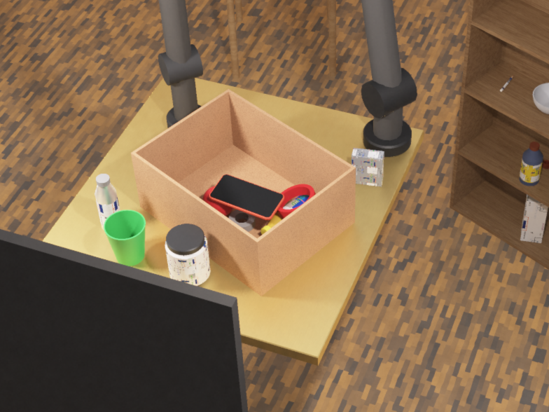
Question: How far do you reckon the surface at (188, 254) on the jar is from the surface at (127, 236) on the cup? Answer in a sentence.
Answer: Measured point to point, the surface at (188, 254) on the jar and the surface at (127, 236) on the cup are 0.21 m apart.

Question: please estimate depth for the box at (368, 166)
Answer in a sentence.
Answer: Seen from the camera, the box at (368, 166) lies at a depth of 2.61 m.

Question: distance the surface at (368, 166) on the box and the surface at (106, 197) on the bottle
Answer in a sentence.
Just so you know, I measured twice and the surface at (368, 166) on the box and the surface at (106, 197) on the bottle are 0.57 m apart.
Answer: The 3D distance between the surface at (368, 166) on the box and the surface at (106, 197) on the bottle comes to 0.57 m.

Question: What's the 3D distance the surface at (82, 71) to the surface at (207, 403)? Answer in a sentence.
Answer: The surface at (82, 71) and the surface at (207, 403) are 2.71 m apart.

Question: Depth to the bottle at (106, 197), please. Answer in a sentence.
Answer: The camera sees the bottle at (106, 197) at a depth of 2.36 m.

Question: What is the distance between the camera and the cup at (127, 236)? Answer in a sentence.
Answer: The depth of the cup at (127, 236) is 2.38 m.

